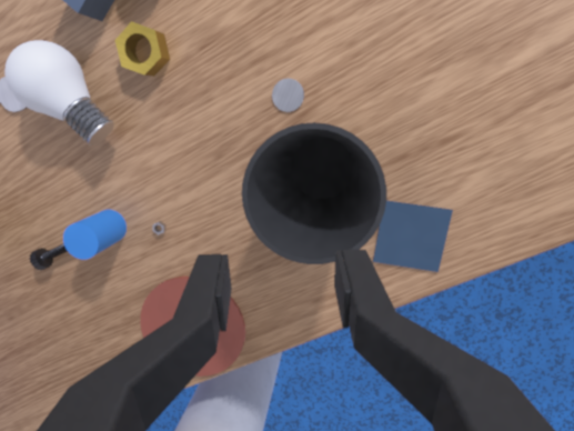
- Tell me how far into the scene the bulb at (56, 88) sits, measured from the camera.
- 285 mm
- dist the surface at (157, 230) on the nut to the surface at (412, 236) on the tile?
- 208 mm
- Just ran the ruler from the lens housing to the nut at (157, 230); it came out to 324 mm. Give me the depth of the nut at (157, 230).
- 324 mm
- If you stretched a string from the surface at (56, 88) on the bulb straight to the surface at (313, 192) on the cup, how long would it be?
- 187 mm
